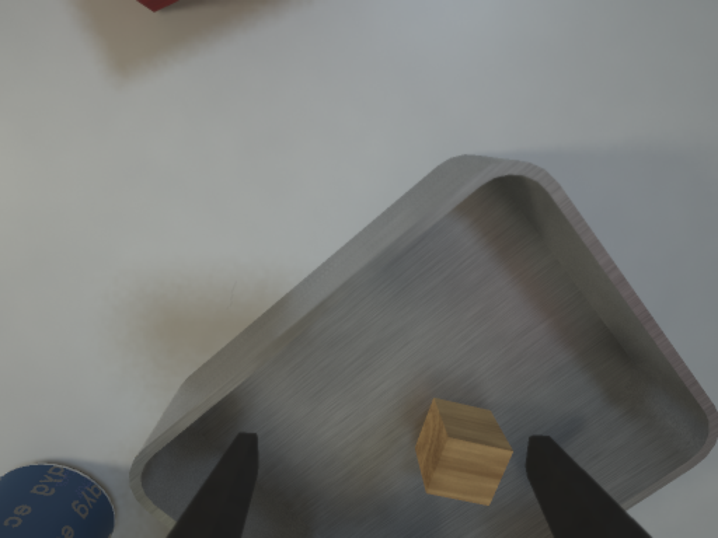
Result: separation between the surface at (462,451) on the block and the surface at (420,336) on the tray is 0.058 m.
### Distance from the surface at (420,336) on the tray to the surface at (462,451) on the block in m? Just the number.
0.058

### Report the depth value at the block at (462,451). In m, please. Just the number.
0.213

